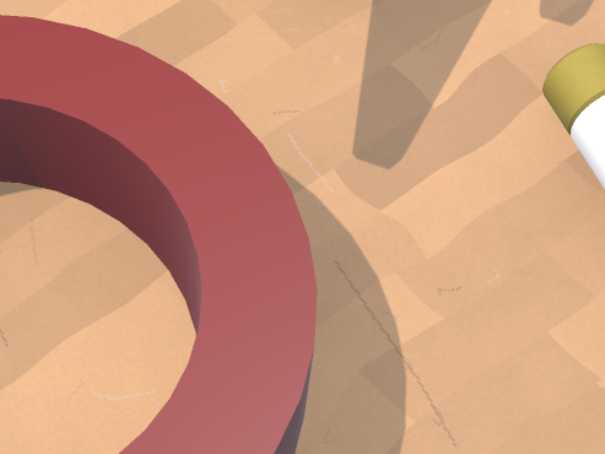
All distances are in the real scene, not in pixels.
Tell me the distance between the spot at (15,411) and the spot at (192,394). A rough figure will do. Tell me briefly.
Roughly 4 centimeters in a straight line.
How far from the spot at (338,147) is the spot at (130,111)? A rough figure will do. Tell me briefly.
roughly 5 centimeters
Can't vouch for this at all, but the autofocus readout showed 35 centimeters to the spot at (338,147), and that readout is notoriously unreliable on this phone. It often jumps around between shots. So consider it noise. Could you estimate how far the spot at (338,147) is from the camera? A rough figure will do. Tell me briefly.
32 centimeters or so.
